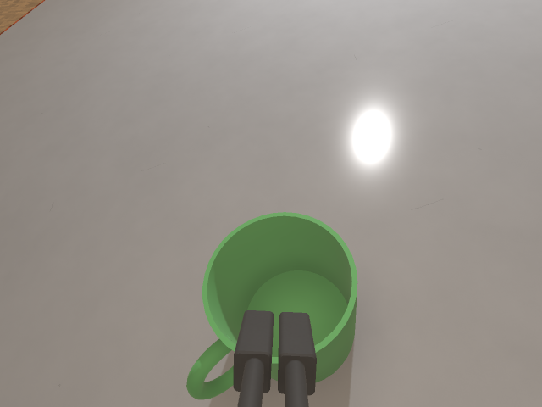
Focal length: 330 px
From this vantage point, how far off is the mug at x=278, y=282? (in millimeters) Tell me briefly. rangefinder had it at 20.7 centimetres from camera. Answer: No need to estimate: it's 207 mm.
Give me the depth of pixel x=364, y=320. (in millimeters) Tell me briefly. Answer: The camera is 187 mm from pixel x=364, y=320.
